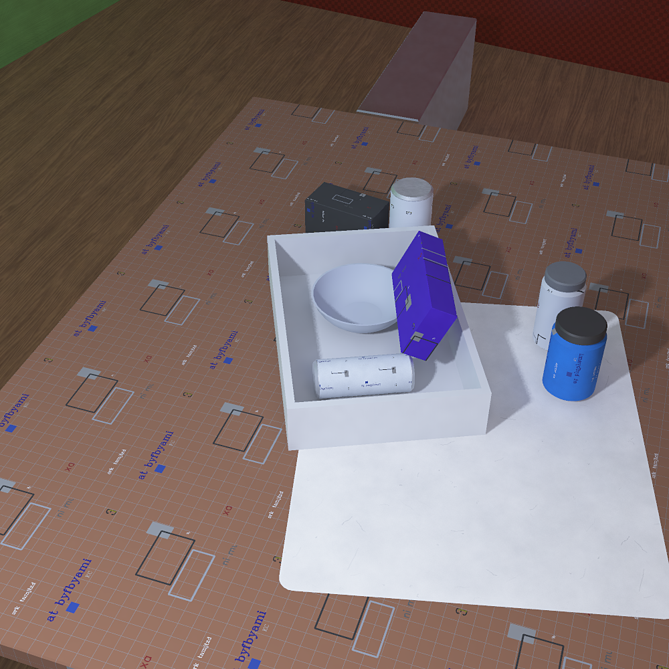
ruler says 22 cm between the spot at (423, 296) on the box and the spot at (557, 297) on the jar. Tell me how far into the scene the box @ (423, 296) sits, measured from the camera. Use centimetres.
153.2 cm.
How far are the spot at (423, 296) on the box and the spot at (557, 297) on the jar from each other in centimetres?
That's given as 22 cm.
